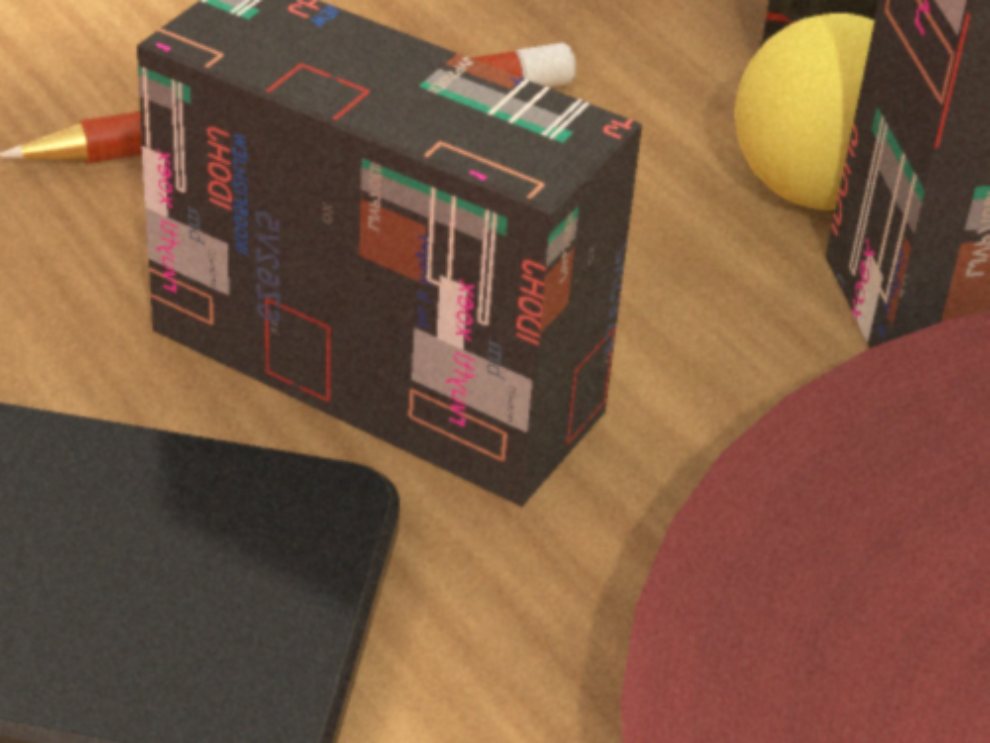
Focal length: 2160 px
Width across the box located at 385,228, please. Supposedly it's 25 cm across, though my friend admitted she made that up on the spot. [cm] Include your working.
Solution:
Distance from the camera ≈ 38.3 cm
Edge pixels: (142, 147), (614, 327)
Size in pixels = √((614 − 142)² + (327 − 147)²) = 505 px
Real size = distance from the camera × size in pixels ÷ focal length = 38.3 × 505 ÷ 2160 = 9.0 cm
